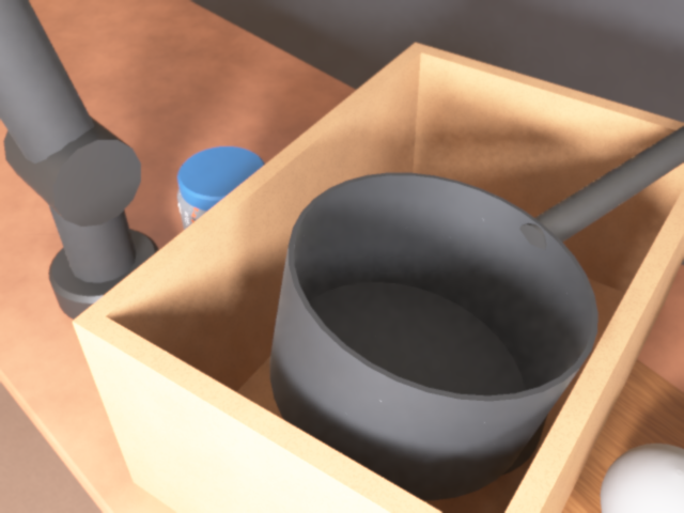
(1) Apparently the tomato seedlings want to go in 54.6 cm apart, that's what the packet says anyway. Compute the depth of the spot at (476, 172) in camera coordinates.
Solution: About 67.6 cm.
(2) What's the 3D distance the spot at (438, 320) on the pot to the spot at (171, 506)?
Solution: About 22.2 cm.
